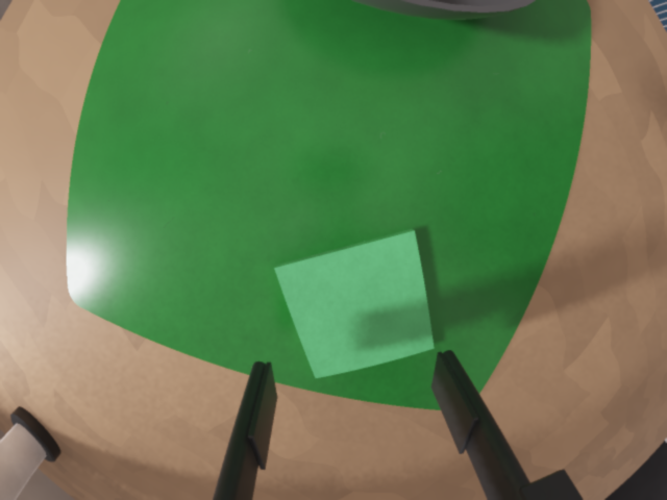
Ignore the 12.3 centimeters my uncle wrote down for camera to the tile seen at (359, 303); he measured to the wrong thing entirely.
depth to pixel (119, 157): 12.9 centimeters.
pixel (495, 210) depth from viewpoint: 13.9 centimeters.
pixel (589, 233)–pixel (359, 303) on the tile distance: 16 centimeters.
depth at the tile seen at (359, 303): 14.6 centimeters.
